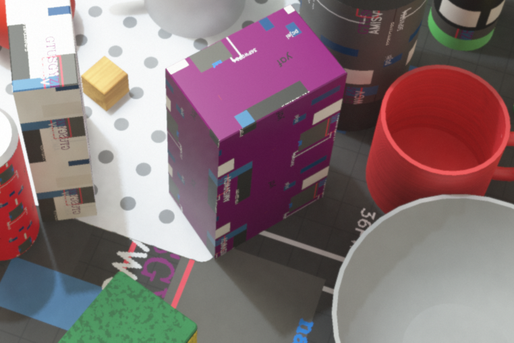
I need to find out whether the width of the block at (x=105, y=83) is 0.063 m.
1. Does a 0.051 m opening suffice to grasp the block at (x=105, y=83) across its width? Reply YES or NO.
YES
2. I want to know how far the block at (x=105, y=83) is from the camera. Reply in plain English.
About 0.908 m.
